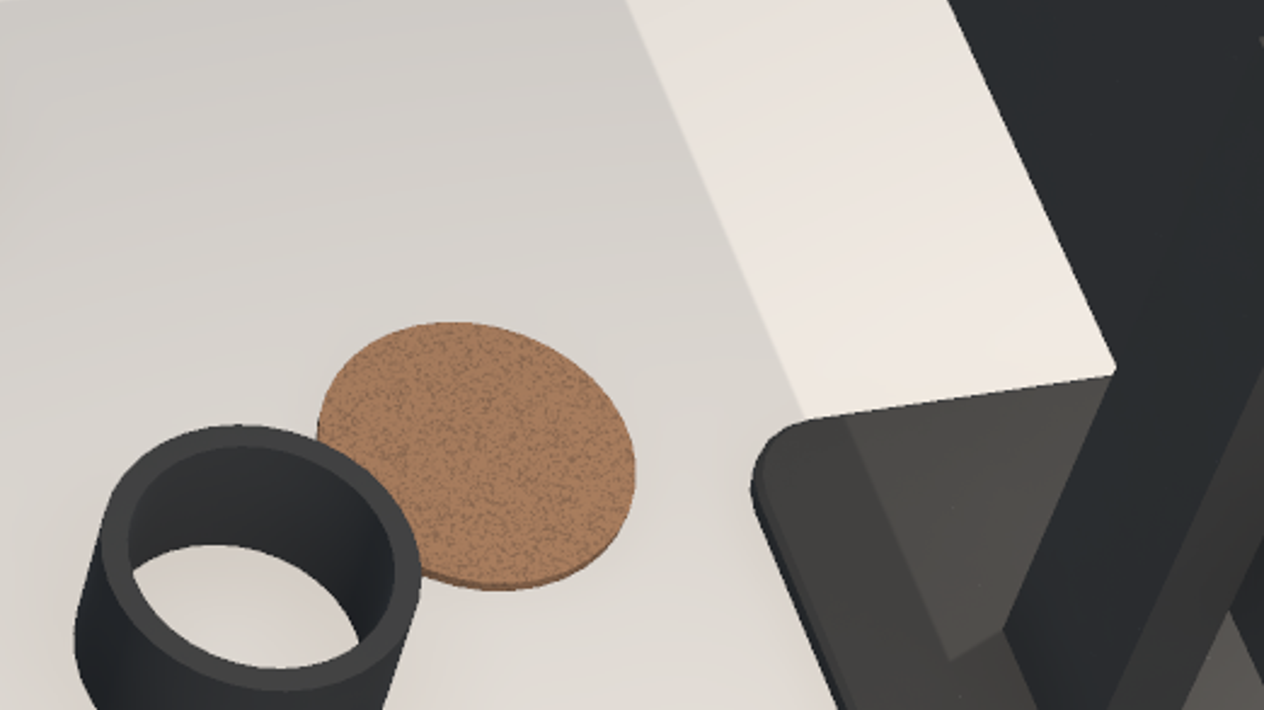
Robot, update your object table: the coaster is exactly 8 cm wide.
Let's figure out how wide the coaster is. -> 8 cm
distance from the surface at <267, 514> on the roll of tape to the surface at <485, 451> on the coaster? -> 7 cm
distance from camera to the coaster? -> 199 cm
